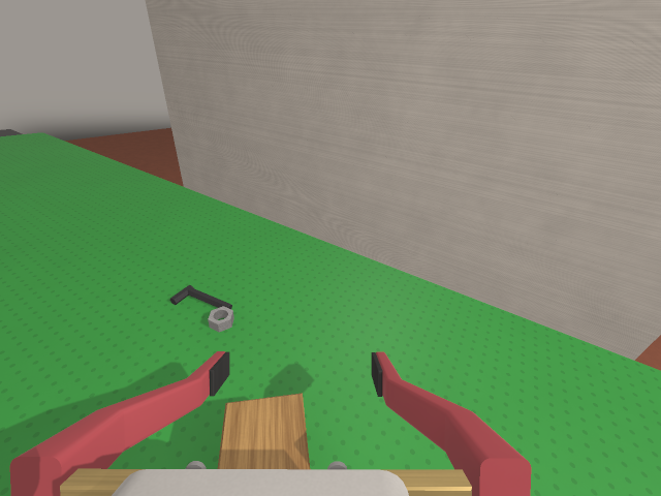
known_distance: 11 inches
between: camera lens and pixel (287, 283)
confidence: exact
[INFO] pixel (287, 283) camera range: 11 inches
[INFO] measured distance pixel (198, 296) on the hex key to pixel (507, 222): 21 inches
